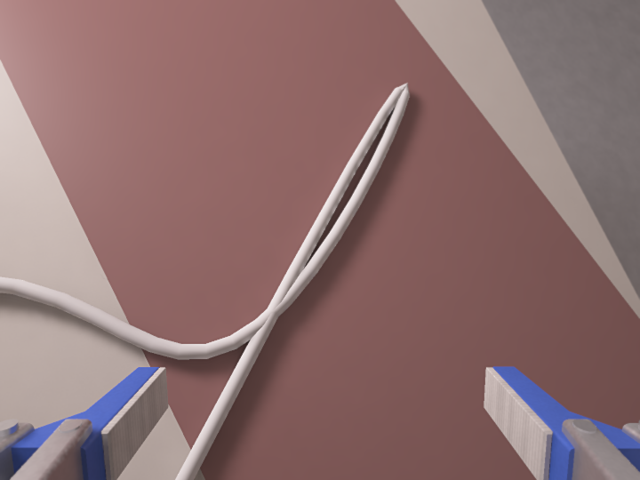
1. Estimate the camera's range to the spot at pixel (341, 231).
19.7 cm
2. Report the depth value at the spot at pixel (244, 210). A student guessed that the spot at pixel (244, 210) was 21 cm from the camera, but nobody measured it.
19.5 cm
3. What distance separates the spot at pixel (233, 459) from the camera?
15.7 cm
